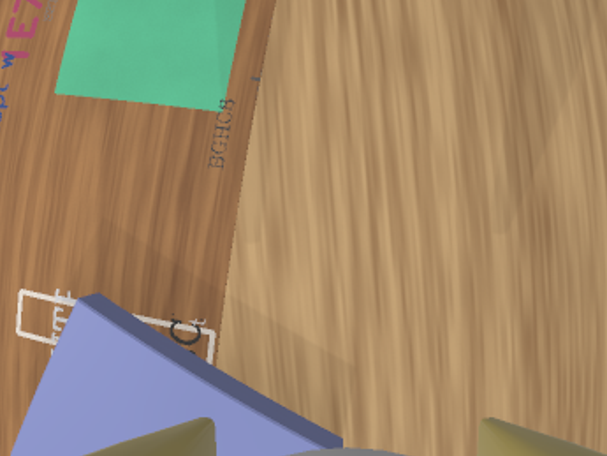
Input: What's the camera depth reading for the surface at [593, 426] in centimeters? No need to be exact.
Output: 19 centimetres
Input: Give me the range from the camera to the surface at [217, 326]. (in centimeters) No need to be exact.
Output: 20 centimetres
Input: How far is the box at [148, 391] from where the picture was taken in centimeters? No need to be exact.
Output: 18 centimetres
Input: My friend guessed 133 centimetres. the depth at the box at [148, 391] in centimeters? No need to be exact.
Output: 18 centimetres
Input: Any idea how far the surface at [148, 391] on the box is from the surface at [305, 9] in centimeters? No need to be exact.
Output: 15 centimetres
